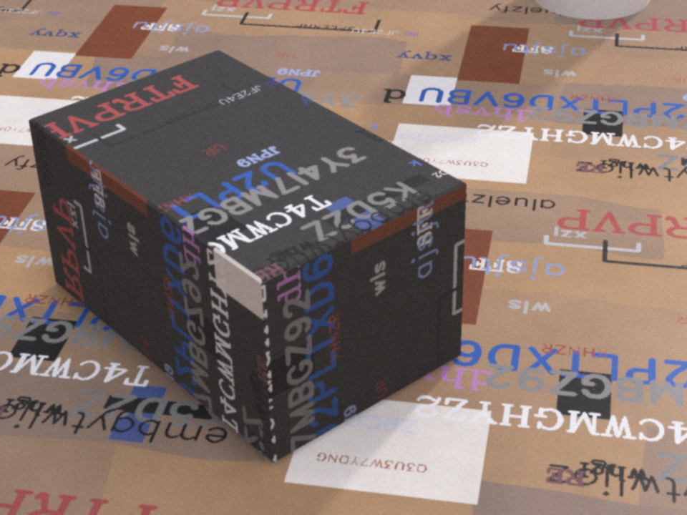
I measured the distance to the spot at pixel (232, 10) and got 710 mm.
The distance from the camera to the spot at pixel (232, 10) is 710 mm.
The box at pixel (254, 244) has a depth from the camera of 401 mm.
